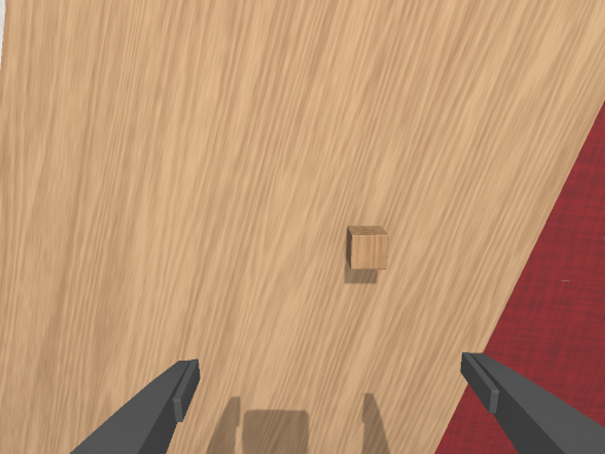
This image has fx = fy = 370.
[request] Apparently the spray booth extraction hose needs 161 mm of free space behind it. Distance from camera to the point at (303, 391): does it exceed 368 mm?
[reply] No
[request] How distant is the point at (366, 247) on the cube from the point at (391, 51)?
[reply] 121 mm
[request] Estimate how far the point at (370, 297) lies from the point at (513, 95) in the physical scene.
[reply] 162 mm
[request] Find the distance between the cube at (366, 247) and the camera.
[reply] 234 mm
